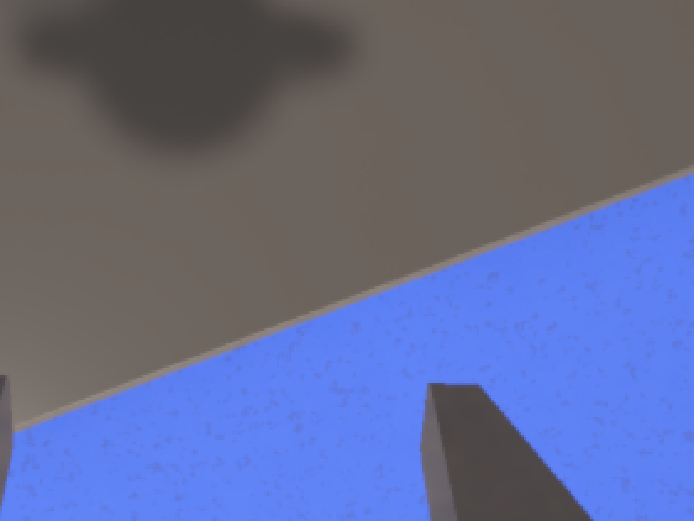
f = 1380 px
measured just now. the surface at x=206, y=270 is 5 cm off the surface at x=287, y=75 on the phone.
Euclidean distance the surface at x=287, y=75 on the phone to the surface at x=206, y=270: 5 cm.
